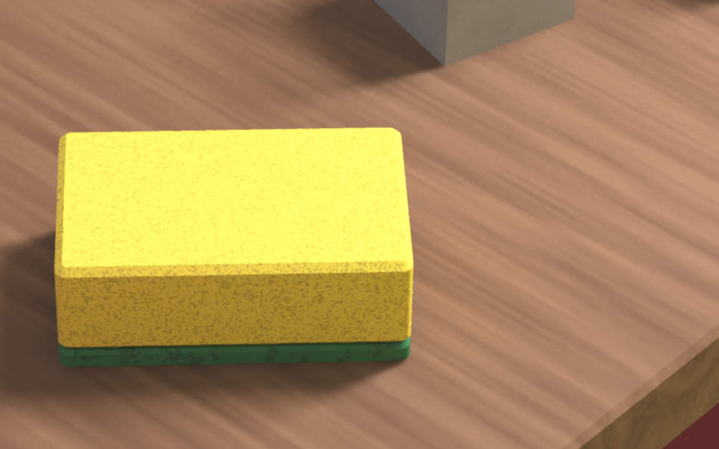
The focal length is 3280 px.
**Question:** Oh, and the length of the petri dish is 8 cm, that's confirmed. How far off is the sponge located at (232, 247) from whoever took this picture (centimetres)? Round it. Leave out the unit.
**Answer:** 85

